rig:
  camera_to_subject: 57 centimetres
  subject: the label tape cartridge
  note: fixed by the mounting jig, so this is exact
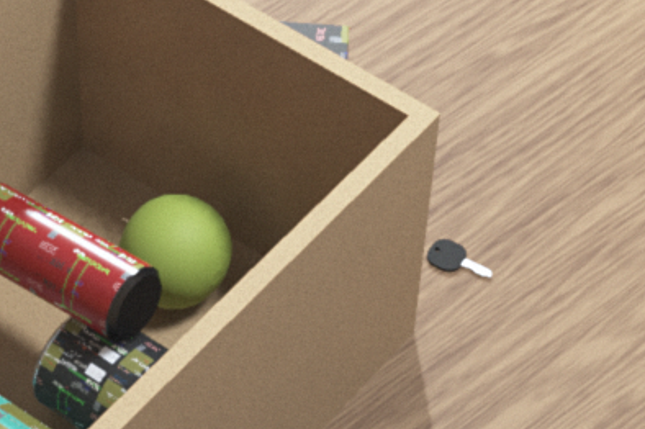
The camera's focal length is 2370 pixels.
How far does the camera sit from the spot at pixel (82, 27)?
164 centimetres
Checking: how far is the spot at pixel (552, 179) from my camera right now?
174 centimetres
